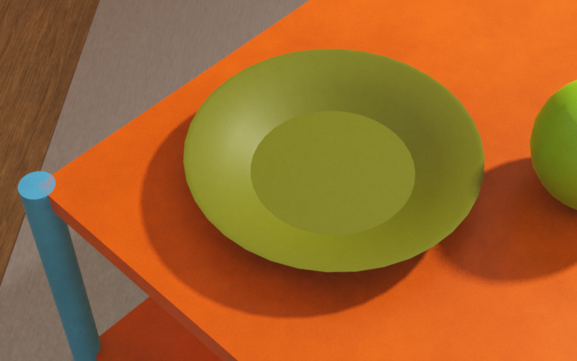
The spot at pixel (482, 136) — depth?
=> Roughly 551mm
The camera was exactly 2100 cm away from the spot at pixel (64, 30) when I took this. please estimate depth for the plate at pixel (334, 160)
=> Roughly 534mm
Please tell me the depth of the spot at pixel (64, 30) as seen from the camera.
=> About 2137mm, going by the photo. Is 2100 cm a typo?
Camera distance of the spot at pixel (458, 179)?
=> Roughly 510mm
